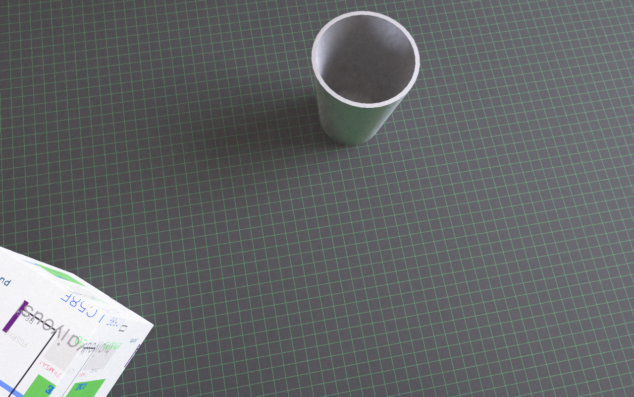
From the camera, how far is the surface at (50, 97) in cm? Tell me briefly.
Maybe 46 centimeters.
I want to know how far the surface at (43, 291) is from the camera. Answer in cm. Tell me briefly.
Roughly 30 centimeters from the viewpoint.
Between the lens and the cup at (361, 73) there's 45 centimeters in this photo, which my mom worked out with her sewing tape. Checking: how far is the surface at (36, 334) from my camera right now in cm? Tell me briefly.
The camera is 30 centimeters from the surface at (36, 334).
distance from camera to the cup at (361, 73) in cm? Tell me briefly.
From what you told me, 45 centimeters.
